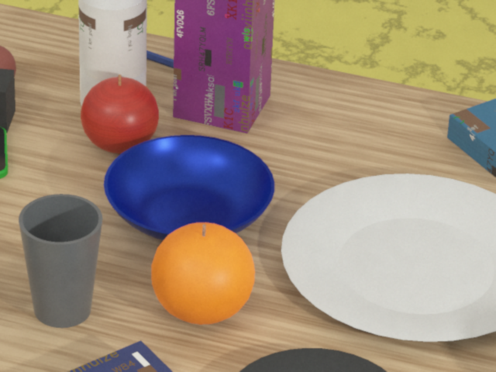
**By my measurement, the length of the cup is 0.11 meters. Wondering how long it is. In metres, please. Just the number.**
0.11

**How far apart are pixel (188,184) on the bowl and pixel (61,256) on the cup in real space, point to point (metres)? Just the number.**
0.24

